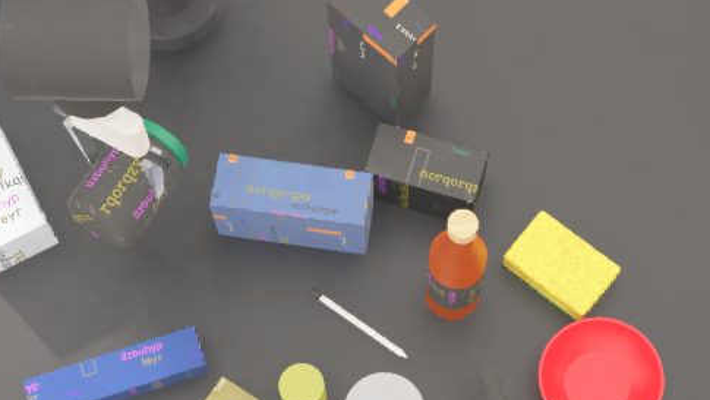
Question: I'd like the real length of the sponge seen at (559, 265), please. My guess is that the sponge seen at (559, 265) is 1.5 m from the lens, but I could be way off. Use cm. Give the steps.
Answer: Distance from the camera ~ 154.6 cm
Edge pixels: (520, 236), (601, 297)
Size in pixels = sqrt((601 - 520)**2 + (297 - 236)**2) = 101 px
Focal length ~ 1390 px
Real size = distance from the camera * size in pixels / focal length = 154.6 * 101 / 1390 = 11.2 cm
